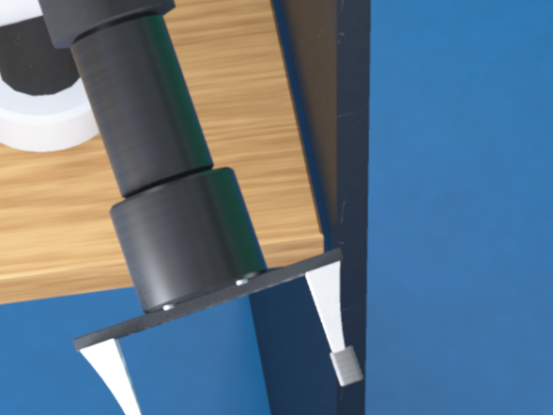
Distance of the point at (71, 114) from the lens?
~1.669 m
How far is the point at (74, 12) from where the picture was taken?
~1.138 m
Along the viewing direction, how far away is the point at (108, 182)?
~1.675 m
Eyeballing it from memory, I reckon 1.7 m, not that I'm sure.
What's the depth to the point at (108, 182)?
~1.675 m
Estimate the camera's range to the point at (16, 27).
~1.63 m
